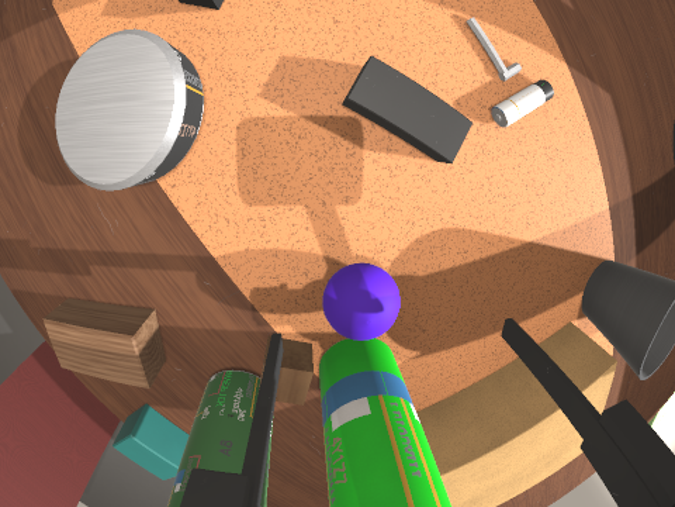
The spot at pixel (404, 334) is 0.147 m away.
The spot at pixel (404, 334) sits 0.147 m from the camera.
